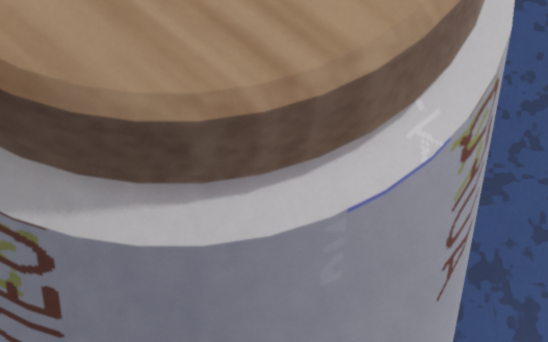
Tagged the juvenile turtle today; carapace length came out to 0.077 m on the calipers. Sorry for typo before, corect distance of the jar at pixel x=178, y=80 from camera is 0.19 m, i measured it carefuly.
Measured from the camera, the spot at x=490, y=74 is 0.216 m away.
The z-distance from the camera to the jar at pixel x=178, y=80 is 0.19 m.
